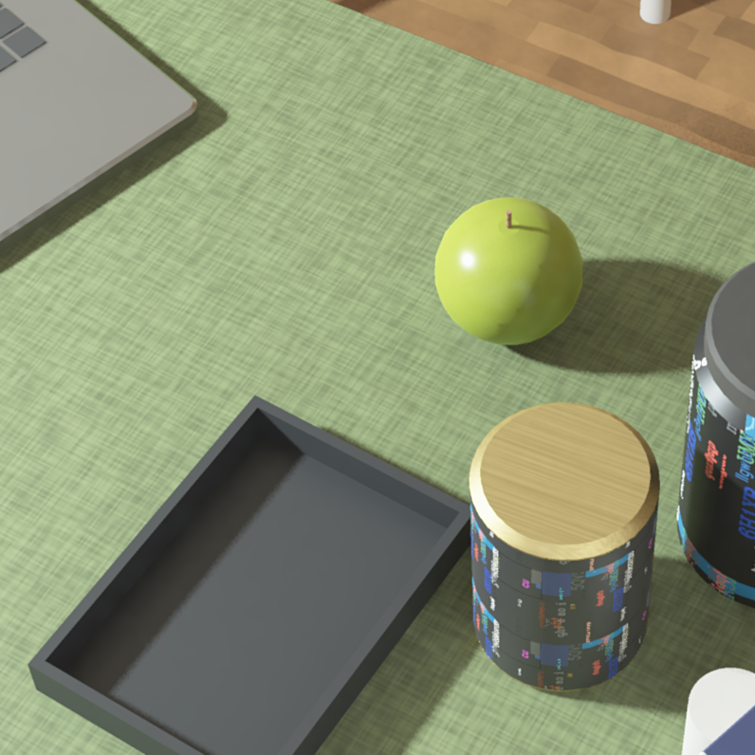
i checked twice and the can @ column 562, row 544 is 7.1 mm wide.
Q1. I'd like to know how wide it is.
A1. It looks closer to 7.1 cm, so I'd double-check that 7.1 mm.

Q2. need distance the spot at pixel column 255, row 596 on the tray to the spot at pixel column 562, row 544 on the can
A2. 17.3 cm.

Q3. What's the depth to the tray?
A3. 98.6 cm.

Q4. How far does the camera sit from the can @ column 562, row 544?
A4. 87 cm.

